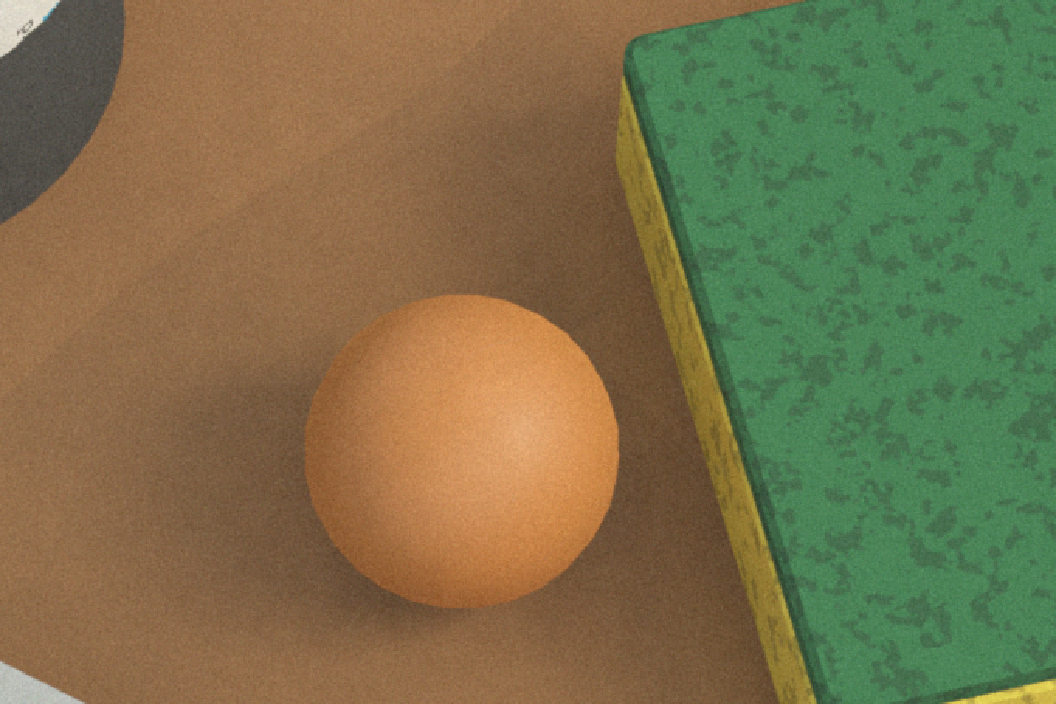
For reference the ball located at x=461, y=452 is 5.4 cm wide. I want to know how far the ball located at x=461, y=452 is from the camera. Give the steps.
True size ≈ 5.4 cm, as given
Edge pixels: (306, 451), (617, 451)
Size in pixels = 617 - 306 = 311 px
Focal length ≈ 5010 px
Depth = focal length · true size / size in pixels = 5010 · 5.4 / 311 = 87.0 cm
